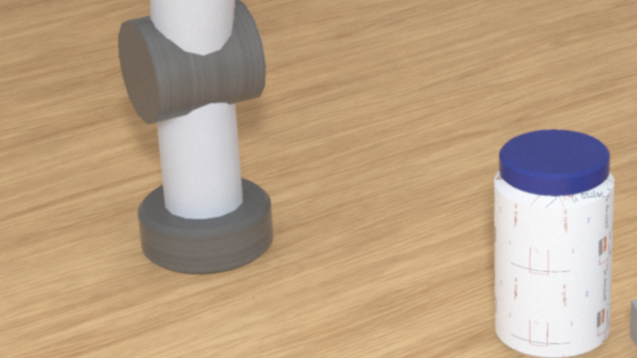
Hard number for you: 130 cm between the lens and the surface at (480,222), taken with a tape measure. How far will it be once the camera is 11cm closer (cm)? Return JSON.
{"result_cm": 119}
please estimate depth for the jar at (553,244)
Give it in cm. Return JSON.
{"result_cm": 108.2}
